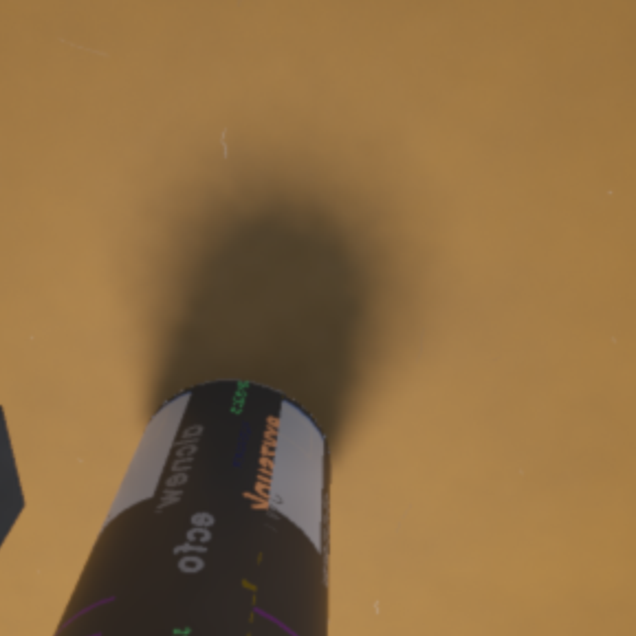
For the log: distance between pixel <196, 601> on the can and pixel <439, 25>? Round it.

About 16 cm apart.

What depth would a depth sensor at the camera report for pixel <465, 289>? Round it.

22 cm, roughly.

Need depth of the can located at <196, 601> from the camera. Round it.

About 15 cm from the camera.

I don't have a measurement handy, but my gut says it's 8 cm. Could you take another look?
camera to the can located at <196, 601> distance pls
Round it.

It's about 15 cm away.

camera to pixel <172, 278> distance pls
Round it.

Estimated at 22 cm.

